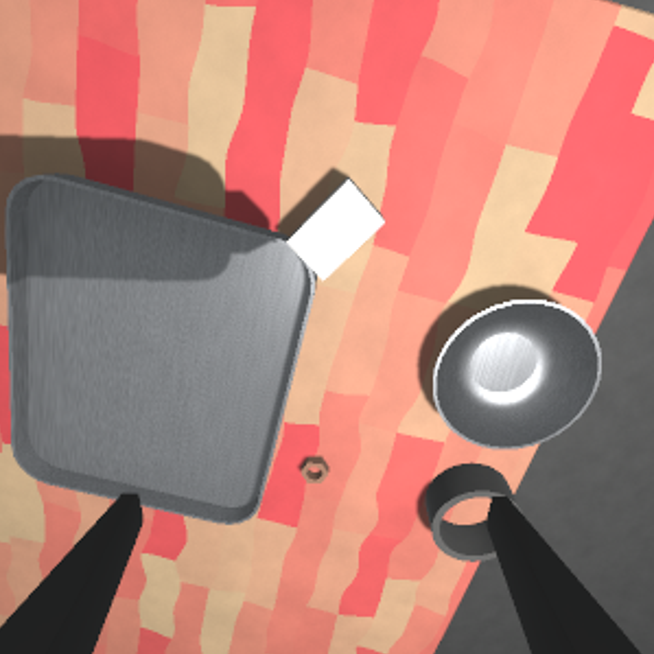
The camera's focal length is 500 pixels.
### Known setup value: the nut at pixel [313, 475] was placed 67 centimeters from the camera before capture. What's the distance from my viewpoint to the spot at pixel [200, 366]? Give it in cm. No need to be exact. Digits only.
63

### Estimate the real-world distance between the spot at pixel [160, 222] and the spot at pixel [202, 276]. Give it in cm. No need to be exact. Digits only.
7

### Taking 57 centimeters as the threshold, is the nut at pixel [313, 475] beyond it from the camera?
yes

